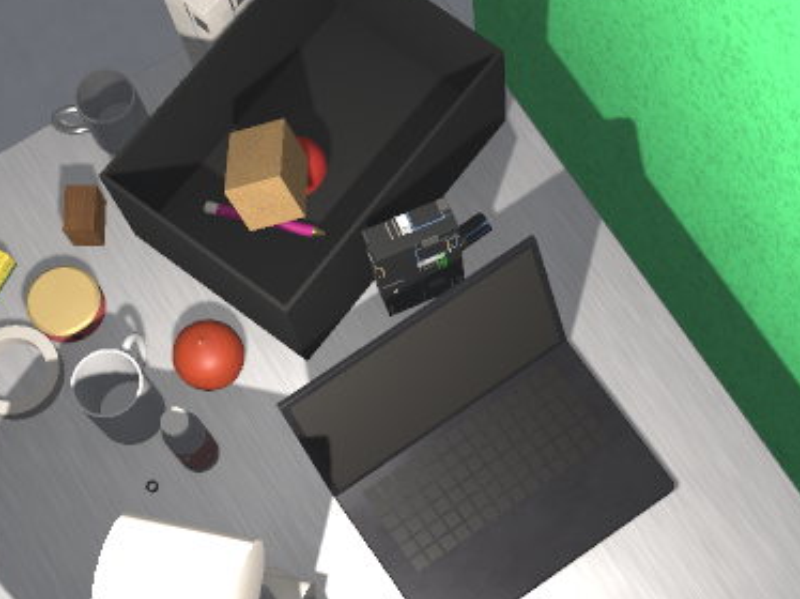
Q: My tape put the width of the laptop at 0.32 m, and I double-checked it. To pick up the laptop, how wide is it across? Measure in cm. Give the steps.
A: True size = 32.0 cm (from the question)
Answer: 32.0 cm
